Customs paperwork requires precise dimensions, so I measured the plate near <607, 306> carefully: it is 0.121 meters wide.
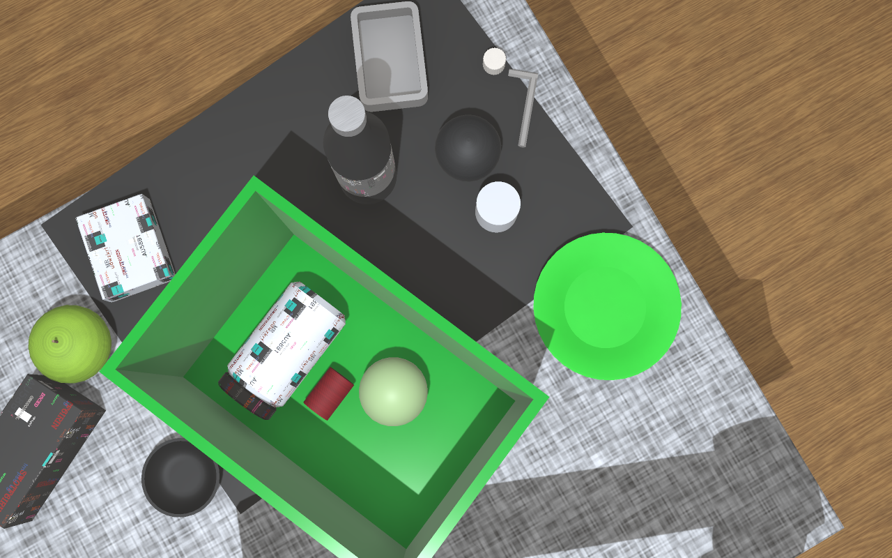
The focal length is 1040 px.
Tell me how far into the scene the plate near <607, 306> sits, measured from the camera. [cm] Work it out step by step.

True size = 12.1 cm (your figure)
Opposite edges: (534, 306), (681, 306)
Size in the image = 681 - 534 = 147 px
Depth = focal length · true size / size in the image = 1040 · 12.1 / 147 = 85.6 cm
